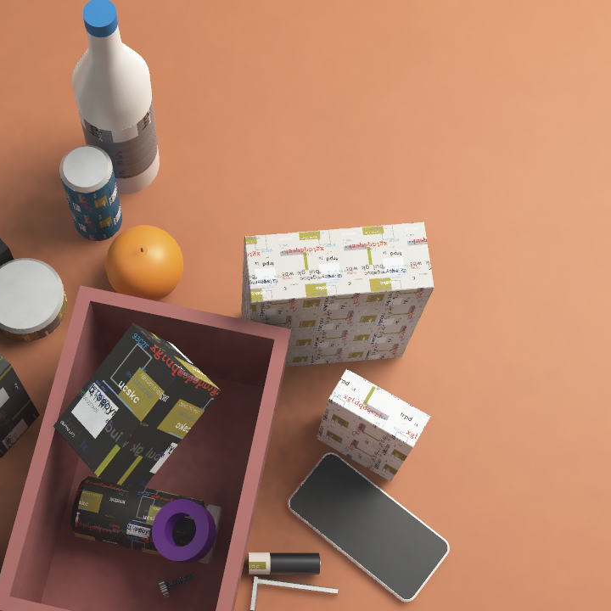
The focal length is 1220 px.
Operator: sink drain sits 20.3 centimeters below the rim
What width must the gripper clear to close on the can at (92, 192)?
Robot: Edge to edge, the can at (92, 192) spans 5.1 centimeters.
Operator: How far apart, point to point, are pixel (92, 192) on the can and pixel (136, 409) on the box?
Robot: Taking depth into account, pixel (92, 192) on the can and pixel (136, 409) on the box are 26.7 centimeters apart.
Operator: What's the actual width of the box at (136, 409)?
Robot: The true width of the box at (136, 409) is 13 centimeters.
